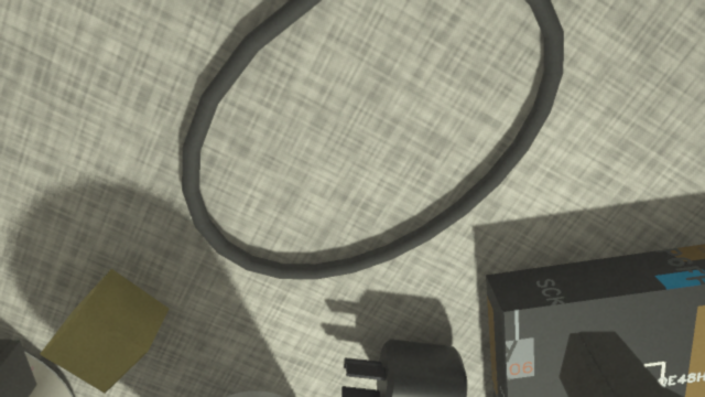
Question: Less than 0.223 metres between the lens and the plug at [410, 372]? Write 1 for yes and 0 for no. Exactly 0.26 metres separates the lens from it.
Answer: 0

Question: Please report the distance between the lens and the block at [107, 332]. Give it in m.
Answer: 0.24 metres

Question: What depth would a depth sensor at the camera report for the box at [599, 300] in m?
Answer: 0.242 metres

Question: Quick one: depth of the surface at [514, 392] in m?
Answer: 0.265 metres

